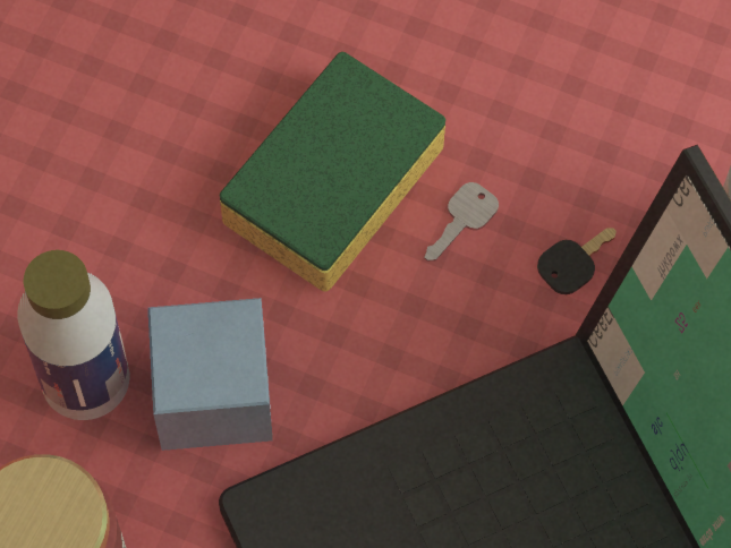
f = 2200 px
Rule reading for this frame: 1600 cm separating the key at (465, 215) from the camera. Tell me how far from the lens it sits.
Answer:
I think there's been a mix-up: it looks like 118.7 cm, not 1600 cm.
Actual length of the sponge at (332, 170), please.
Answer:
11.4 cm
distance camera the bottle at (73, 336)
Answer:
104.6 cm
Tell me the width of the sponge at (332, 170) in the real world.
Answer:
7.7 cm
